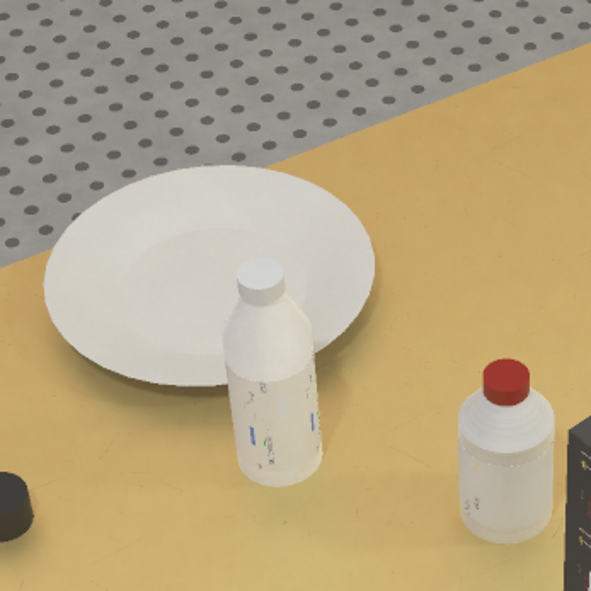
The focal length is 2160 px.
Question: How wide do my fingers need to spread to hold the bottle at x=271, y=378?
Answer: 6 cm

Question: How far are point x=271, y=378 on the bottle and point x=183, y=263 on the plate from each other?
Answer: 26 cm

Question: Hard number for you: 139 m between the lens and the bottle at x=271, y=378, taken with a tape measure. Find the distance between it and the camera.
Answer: I think there's been a mix-up: it looks like 139 cm, not 139 m.

